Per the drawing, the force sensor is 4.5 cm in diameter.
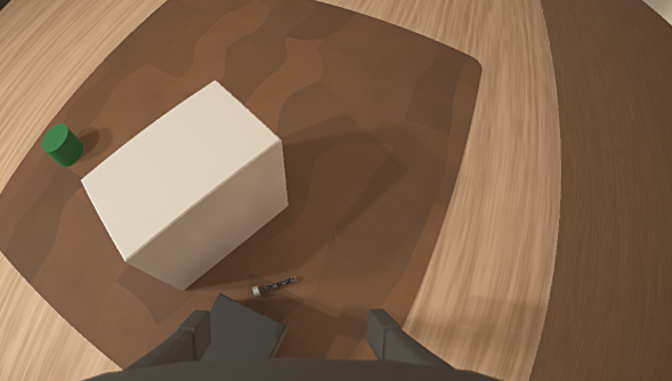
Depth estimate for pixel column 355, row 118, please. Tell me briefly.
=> Maybe 28.2 cm.
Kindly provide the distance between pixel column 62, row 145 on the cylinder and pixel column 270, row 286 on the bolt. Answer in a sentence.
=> That's roughly 21.5 cm.
